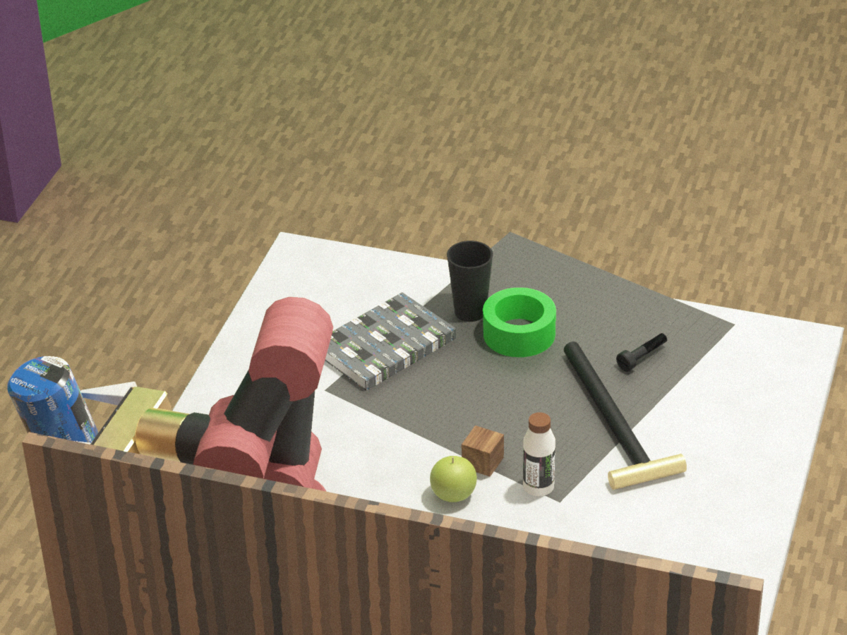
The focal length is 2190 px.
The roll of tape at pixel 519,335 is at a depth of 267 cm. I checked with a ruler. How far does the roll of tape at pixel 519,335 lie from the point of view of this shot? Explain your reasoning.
Depth = 267.0 cm (your figure)
No estimate is needed, so the answer is 267.0 cm.
